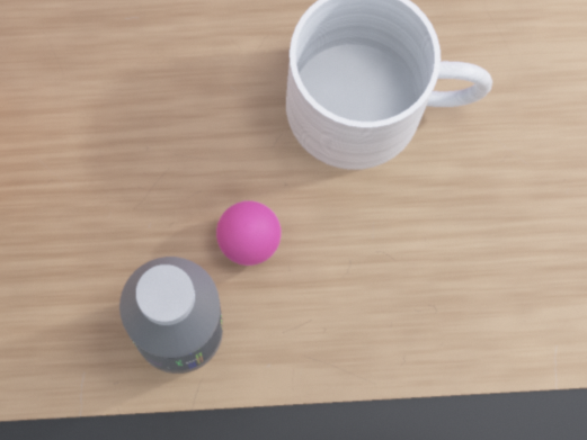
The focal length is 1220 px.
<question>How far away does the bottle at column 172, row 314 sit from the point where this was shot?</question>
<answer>629 millimeters</answer>
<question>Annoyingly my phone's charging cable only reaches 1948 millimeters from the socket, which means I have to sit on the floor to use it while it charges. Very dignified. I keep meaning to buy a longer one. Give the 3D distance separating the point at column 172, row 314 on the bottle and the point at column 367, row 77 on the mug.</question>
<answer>241 millimeters</answer>
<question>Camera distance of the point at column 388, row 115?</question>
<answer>785 millimeters</answer>
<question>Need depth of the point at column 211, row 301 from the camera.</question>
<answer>662 millimeters</answer>
